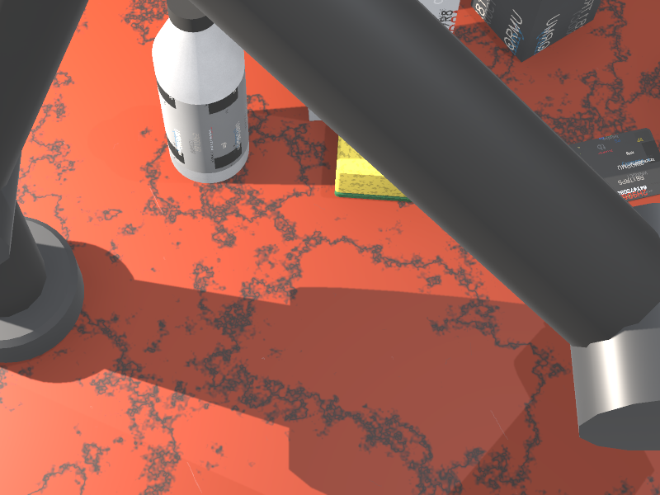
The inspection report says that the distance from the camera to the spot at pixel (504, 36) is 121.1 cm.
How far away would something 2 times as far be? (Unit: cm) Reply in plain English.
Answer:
It works out to 242.2 cm.
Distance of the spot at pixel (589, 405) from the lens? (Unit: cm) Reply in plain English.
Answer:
Depth: 60.3 cm.
